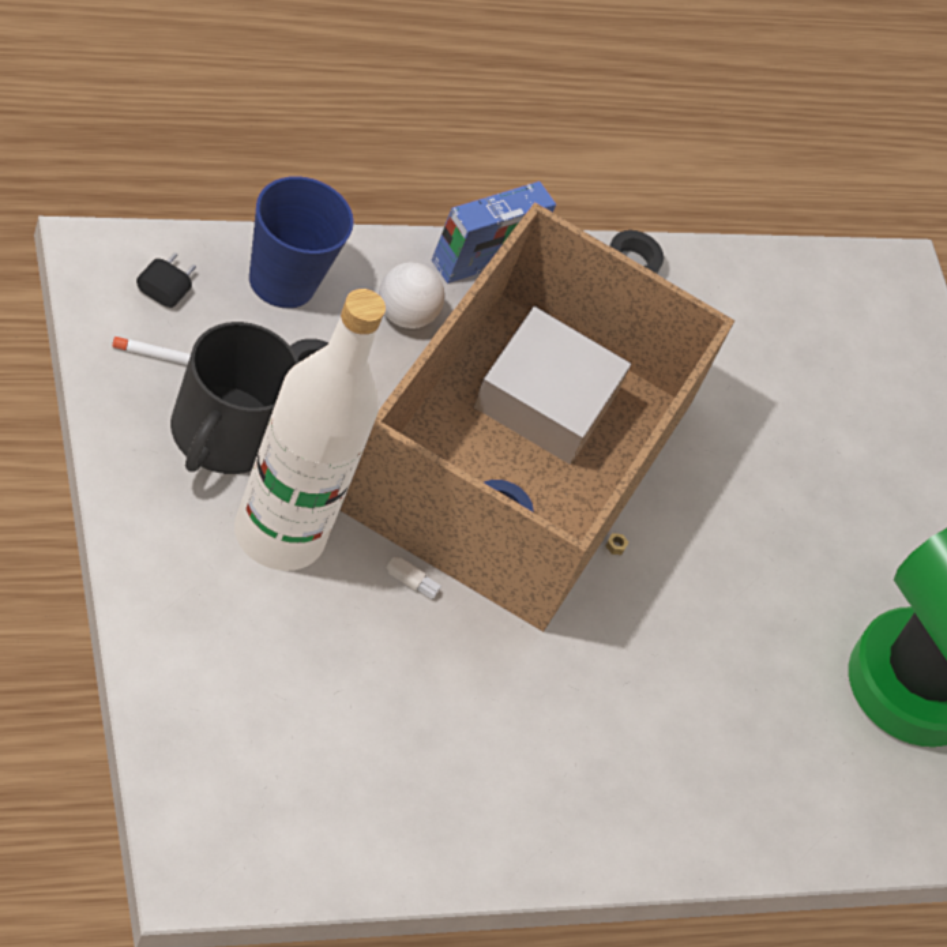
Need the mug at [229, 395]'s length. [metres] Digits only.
0.13
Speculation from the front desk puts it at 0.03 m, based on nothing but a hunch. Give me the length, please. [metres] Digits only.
0.13
